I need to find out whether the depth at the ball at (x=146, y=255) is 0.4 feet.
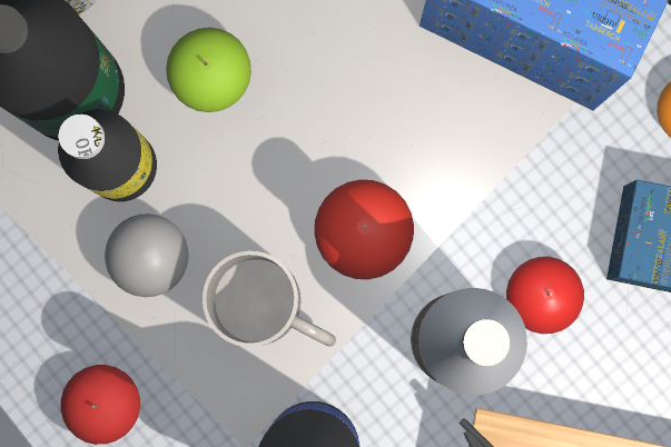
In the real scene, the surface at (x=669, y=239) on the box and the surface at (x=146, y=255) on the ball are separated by 1.3 feet, point to point.
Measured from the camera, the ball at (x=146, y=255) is 4.6 feet away.
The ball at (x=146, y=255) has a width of 0.2 feet.
